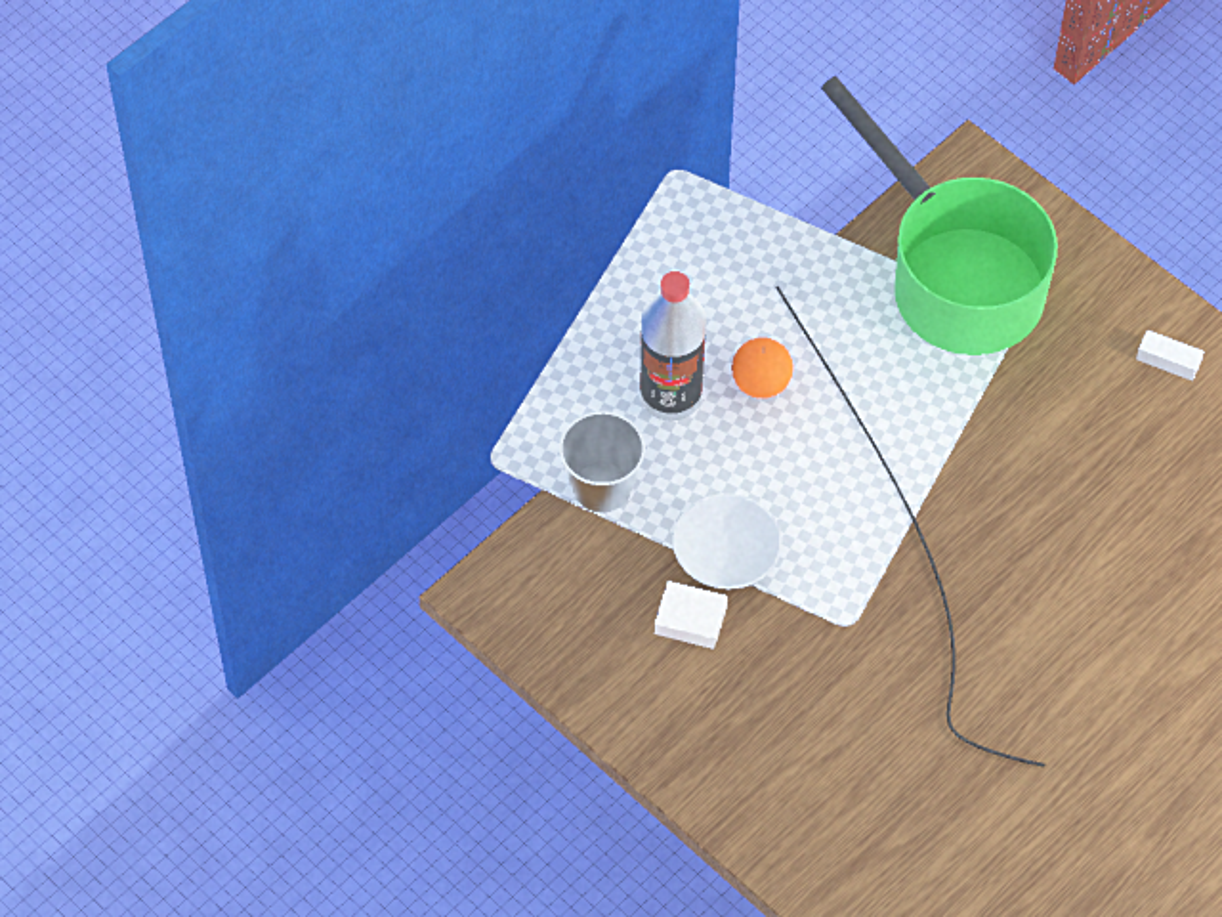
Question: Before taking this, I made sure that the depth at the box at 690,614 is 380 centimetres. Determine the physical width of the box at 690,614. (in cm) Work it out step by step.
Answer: Distance from the camera ≈ 380.0 cm (given)
Edge pixels: (661, 607), (720, 622)
Apparent size = √((720 − 661)² + (622 − 607)²) = 61 px
Focal length ≈ 3540 px
Physical size = distance from the camera × apparent size / focal length = 380.0 × 61 / 3540 = 6.5 cm
